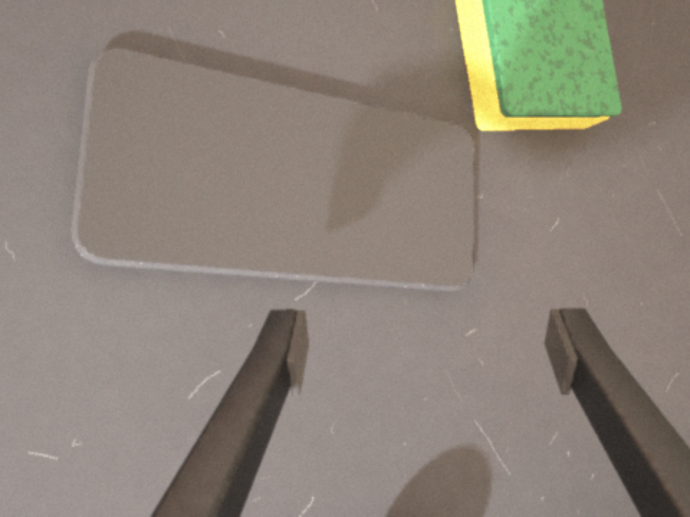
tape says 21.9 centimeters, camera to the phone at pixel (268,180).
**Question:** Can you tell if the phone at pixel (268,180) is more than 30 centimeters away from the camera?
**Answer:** No

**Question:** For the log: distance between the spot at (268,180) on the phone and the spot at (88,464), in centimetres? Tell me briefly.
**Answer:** Straight line: 11.4 centimeters.

